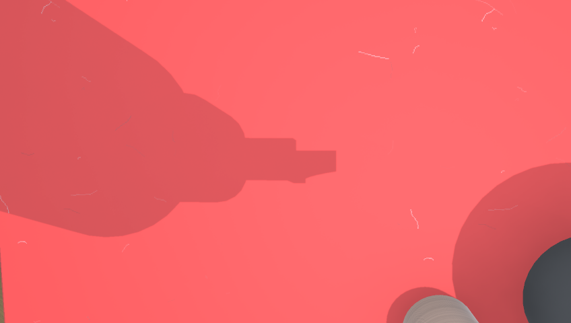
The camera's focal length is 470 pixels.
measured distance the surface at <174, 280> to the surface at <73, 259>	5.5 centimeters
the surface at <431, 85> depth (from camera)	22.6 centimeters
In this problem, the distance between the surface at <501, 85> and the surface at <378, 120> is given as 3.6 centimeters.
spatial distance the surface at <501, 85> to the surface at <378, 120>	3.6 centimeters
